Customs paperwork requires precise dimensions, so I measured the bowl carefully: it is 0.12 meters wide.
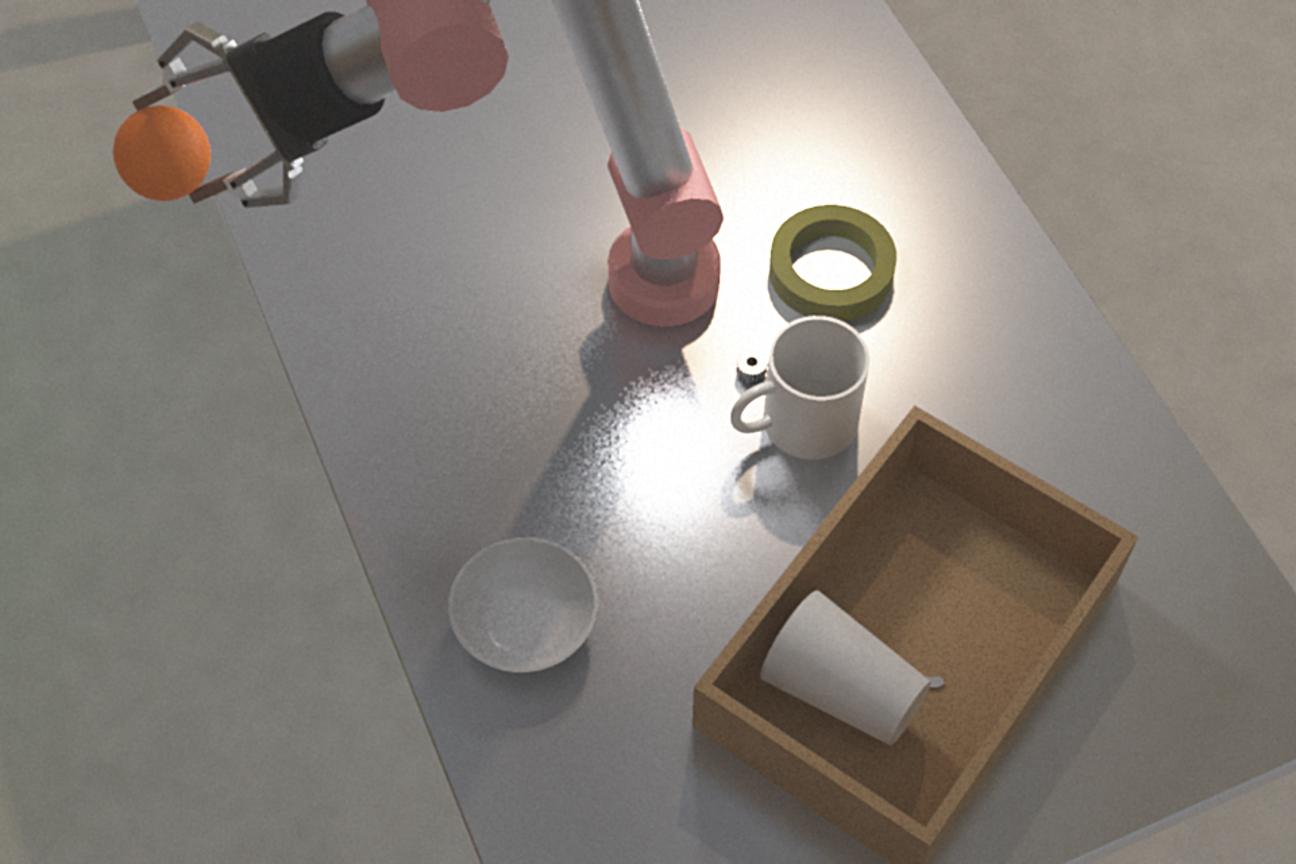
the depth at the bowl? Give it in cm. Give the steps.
Actual span = 12.0 cm (your figure)
Opposite edges: (448, 604), (597, 604)
Span in the image = 597 - 448 = 149 px
Focal length ≈ 1830 px
Depth = focal length * actual span / span in the image = 1830 * 12.0 / 149 = 147.4 cm
